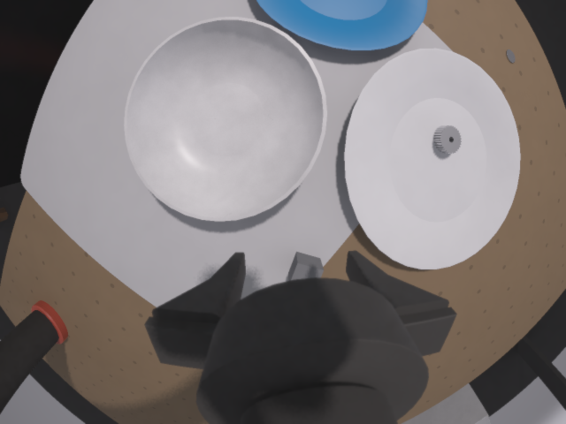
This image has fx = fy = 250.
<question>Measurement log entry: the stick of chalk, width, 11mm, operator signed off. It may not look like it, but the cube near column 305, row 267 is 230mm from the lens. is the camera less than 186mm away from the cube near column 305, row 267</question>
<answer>no</answer>
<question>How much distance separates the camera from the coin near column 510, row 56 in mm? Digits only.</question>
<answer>185</answer>
